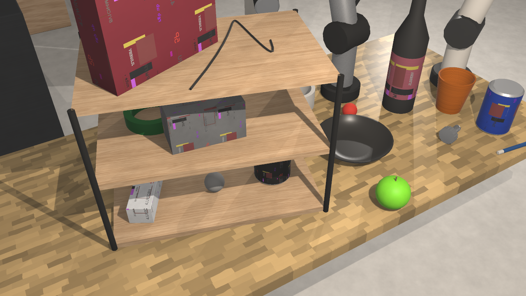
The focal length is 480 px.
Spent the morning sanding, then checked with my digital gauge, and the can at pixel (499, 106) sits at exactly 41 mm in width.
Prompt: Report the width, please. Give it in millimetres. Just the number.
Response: 41

